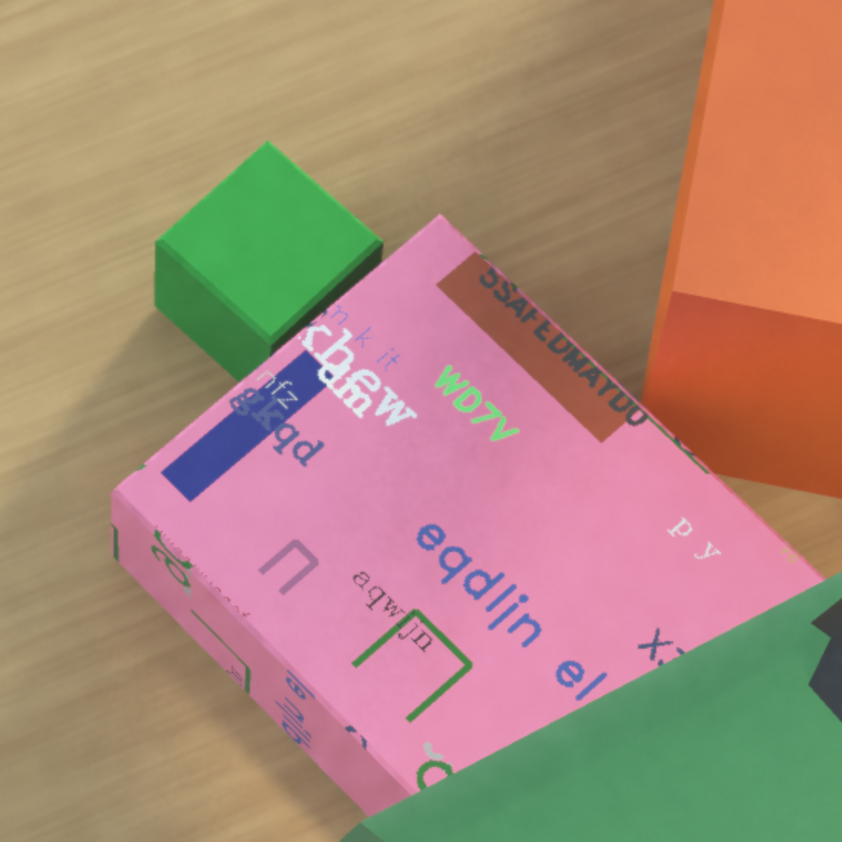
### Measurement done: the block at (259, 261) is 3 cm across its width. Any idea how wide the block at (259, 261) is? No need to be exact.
3 cm

